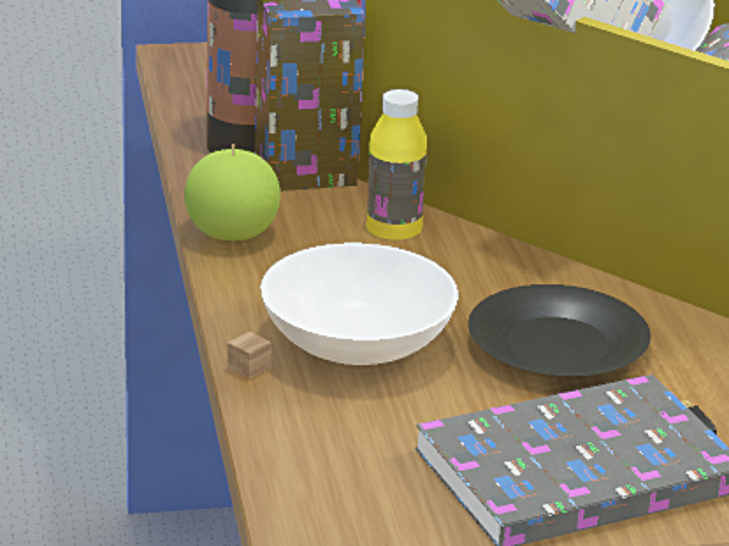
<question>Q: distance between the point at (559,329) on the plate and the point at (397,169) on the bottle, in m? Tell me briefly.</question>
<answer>approx 0.21 metres</answer>
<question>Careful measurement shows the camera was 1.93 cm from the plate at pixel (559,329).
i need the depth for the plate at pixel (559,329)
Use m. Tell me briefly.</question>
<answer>I think there's been a mix-up: it looks like 1.93 metres, not 1.93 cm.</answer>
